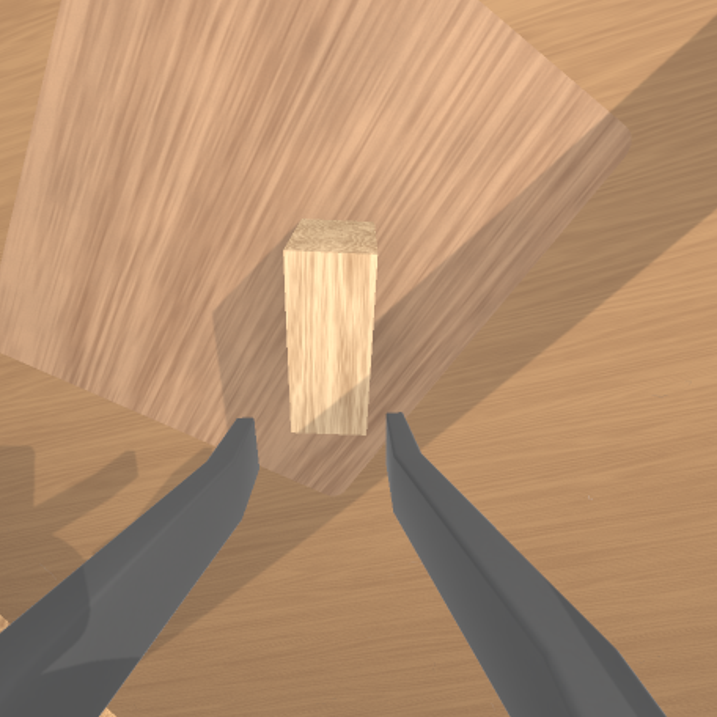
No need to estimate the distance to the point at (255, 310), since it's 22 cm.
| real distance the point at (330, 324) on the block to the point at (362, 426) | 5.2 cm |
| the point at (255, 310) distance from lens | 22 cm |
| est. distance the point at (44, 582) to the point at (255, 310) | 29.4 cm |
